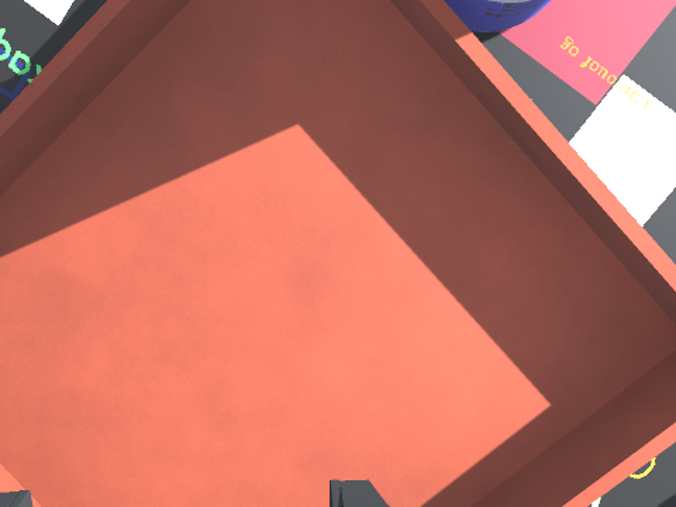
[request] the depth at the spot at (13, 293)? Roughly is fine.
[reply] 24 centimeters
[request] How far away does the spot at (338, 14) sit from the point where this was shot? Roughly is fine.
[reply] 22 centimeters
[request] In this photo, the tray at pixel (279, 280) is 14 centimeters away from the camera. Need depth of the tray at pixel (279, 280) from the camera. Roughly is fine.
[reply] 14 centimeters
